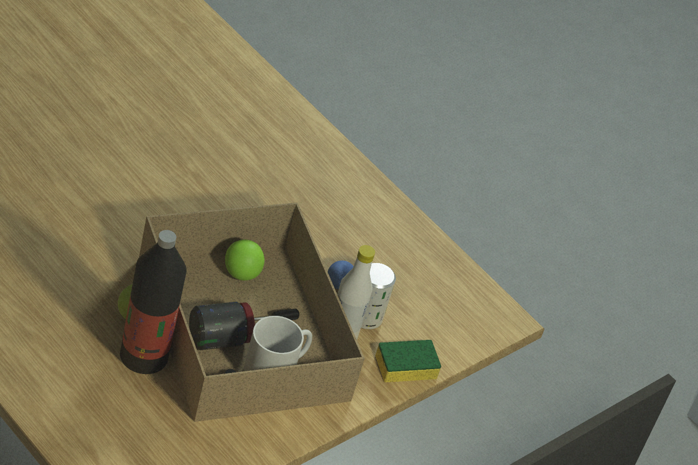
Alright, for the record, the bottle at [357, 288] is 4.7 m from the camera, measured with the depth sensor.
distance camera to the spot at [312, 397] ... 4.65 m
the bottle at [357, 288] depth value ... 4.7 m
